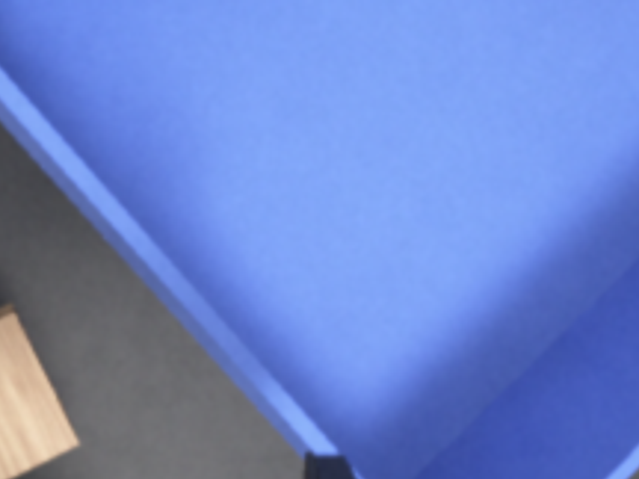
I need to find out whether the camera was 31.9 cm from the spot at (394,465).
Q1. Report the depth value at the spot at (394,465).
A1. Roughly 28.4 cm.

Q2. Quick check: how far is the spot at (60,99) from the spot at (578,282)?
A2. Approximately 16.5 cm.

